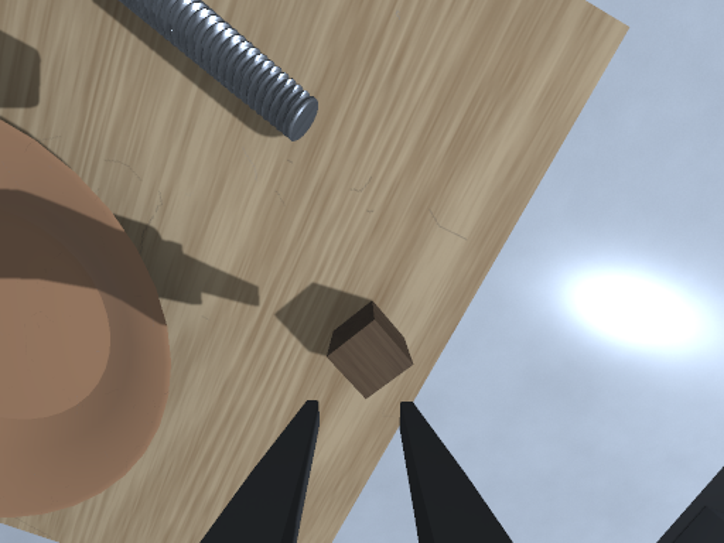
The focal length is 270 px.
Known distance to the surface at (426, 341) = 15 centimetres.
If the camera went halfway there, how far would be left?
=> That would be 7.5 centimetres.
